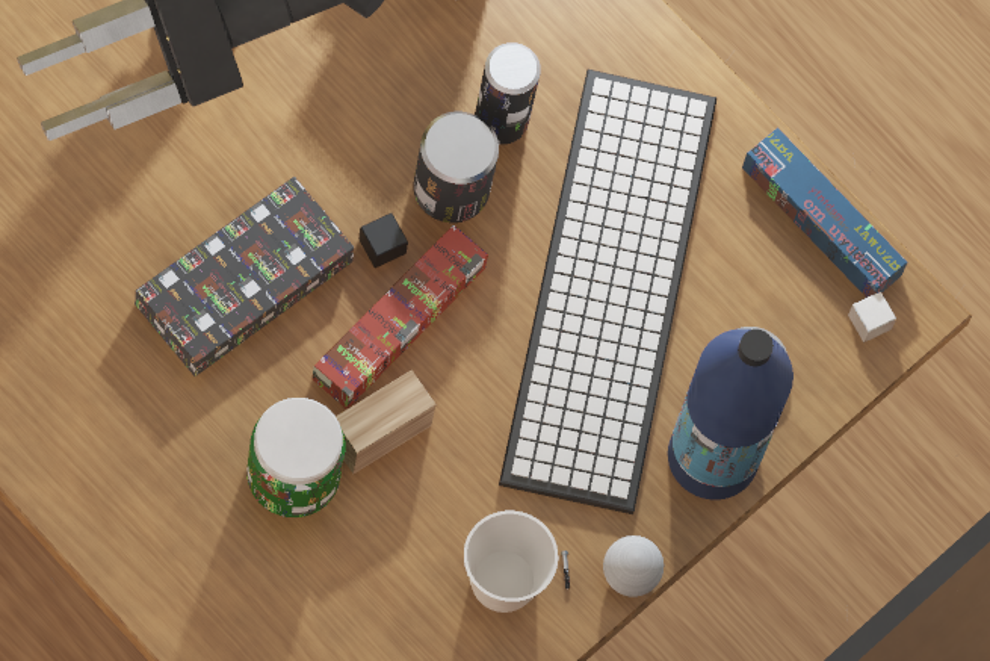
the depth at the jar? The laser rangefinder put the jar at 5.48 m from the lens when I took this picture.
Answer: 5.48 m
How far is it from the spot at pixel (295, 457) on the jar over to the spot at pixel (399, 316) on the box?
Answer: Approx. 0.25 m
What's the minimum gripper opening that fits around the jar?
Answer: Approx. 0.1 m
